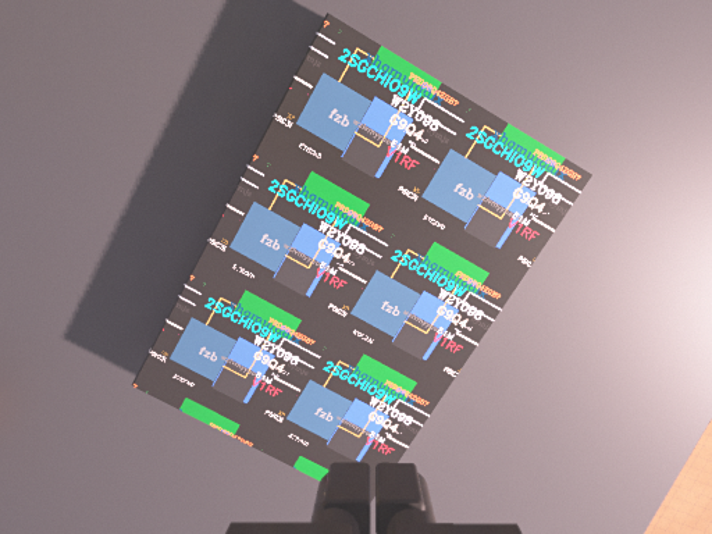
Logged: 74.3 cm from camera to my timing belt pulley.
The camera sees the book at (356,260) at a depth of 29.2 cm.
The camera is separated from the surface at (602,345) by 33.8 cm.
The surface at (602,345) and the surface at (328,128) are 18.6 cm apart.
